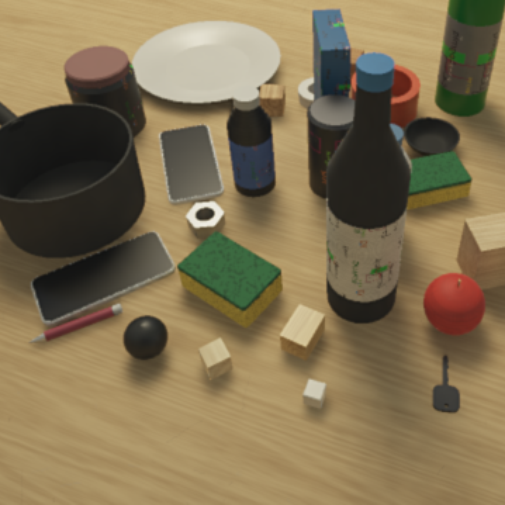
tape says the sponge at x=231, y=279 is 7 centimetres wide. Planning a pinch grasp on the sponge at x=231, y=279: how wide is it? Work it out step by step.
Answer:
True size = 7.0 cm (your figure)
Answer: 7.0 cm
